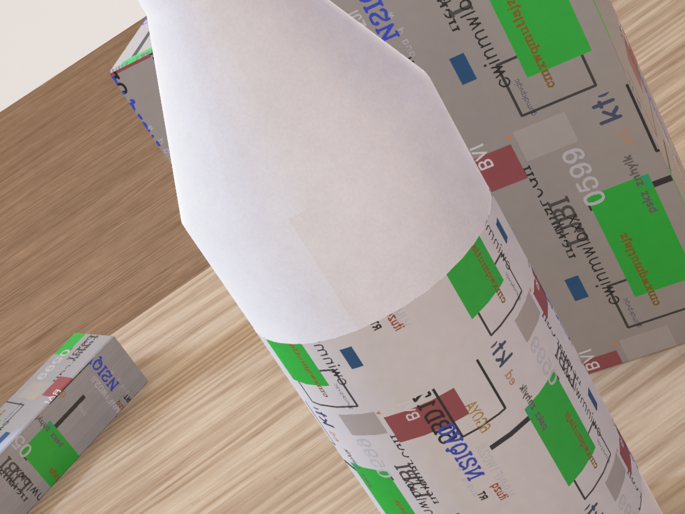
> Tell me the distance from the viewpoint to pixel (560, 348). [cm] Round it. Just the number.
33
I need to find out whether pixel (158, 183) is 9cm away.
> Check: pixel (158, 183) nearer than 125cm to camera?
No.
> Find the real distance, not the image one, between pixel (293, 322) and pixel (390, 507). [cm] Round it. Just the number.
7
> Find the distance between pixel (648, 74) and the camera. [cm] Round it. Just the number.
67
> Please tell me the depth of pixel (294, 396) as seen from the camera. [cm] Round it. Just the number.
58
